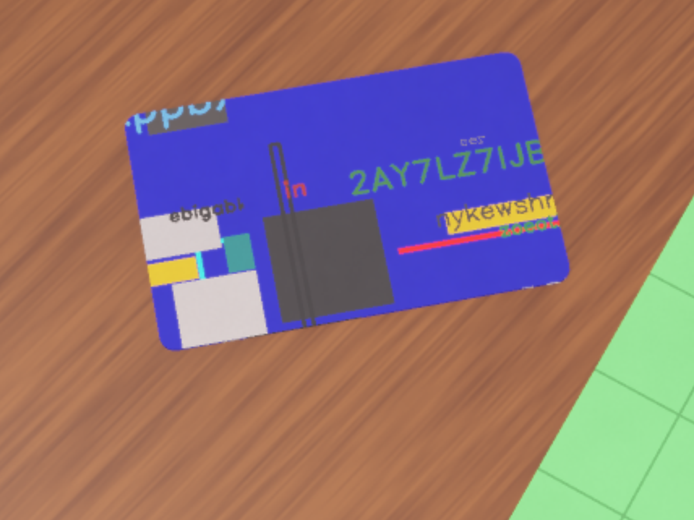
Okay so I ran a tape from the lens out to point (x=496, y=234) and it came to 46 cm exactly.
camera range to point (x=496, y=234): 46 cm
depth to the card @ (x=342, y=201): 46 cm
